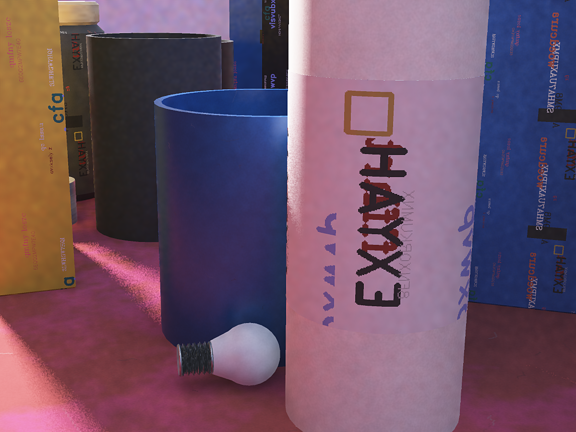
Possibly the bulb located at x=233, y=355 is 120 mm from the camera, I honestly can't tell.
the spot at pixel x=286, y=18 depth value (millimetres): 563
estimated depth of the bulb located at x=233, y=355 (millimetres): 283
